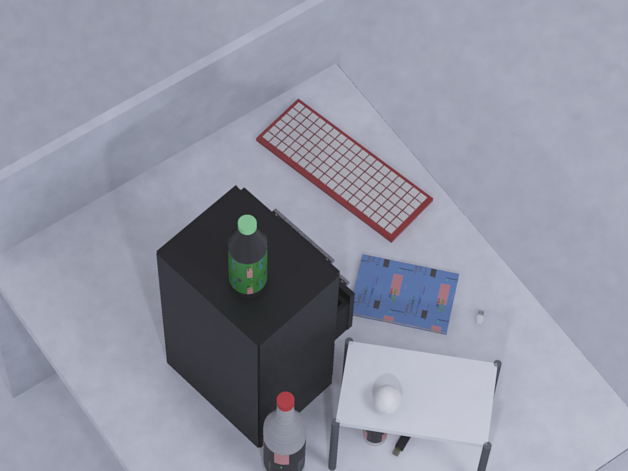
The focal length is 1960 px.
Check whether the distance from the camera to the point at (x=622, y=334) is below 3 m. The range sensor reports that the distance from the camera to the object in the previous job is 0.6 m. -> Nope
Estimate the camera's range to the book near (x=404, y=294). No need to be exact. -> I'd say 3.8 m.
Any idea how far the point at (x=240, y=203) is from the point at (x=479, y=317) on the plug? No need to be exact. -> Around 0.6 m, point to point.
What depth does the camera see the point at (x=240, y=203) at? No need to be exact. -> I'd say 3.4 m.
